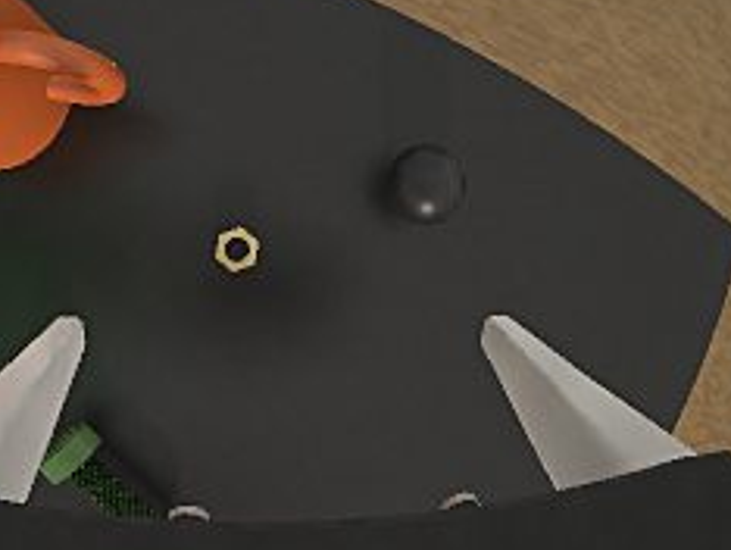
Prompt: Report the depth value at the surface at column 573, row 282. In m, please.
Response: 0.26 m

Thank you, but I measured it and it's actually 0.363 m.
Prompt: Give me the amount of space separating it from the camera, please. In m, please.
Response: 0.363 m

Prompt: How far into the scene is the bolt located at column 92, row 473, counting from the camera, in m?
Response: 0.279 m

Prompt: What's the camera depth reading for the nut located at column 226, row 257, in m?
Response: 0.296 m

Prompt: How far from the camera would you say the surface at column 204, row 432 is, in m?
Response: 0.318 m

